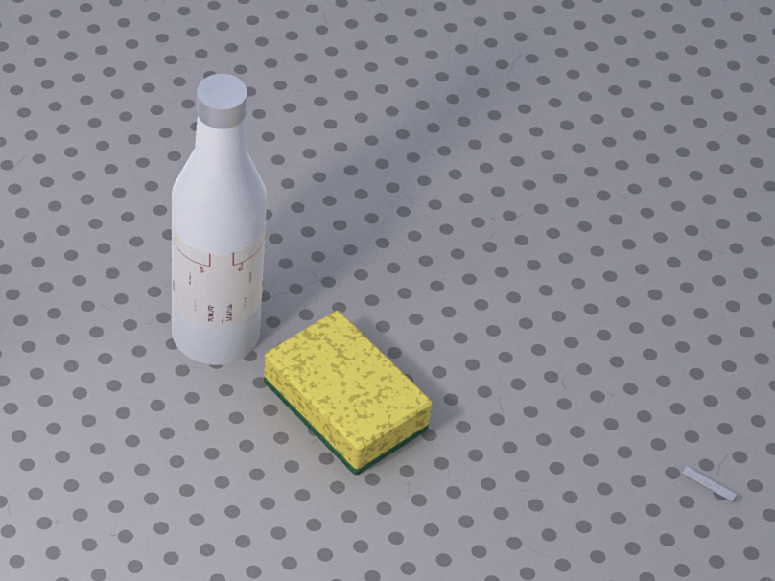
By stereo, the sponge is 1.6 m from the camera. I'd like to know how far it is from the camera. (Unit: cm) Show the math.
Distance = 160.0 cm (as stated)
So the depth is 160.0 cm.
